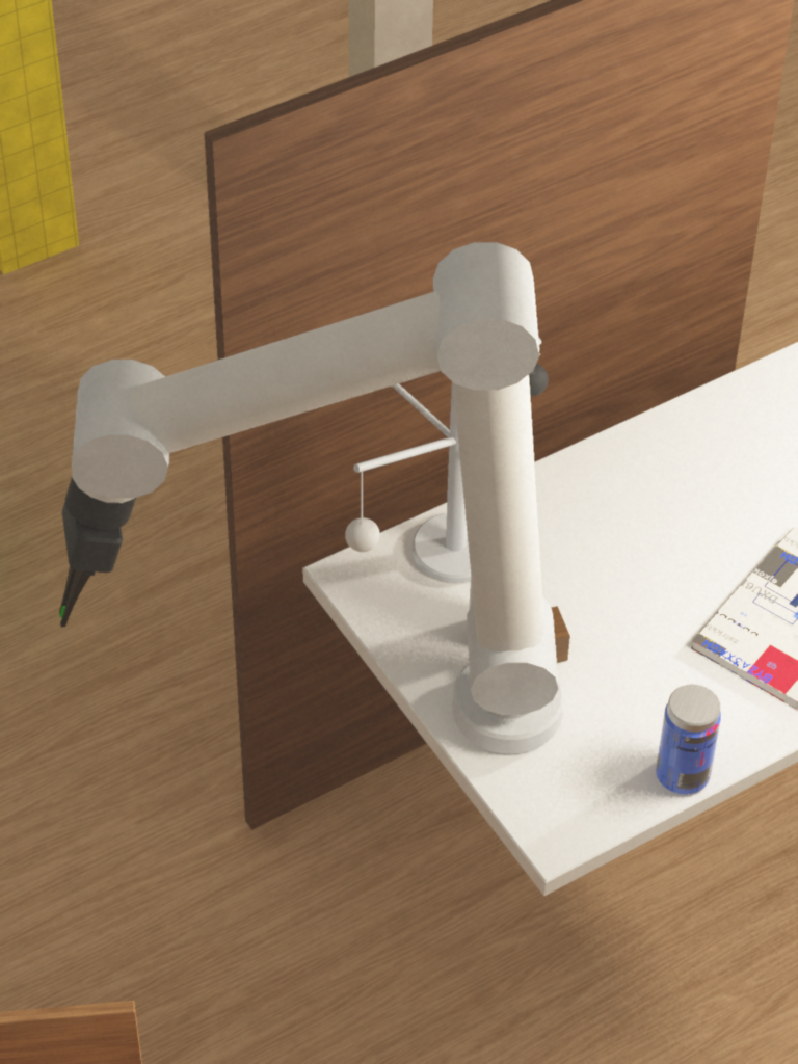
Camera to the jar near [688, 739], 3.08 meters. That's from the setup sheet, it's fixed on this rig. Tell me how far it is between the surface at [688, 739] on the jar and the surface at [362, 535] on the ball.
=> 0.49 meters
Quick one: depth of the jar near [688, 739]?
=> 3.08 meters
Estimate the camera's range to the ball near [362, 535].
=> 3.21 meters
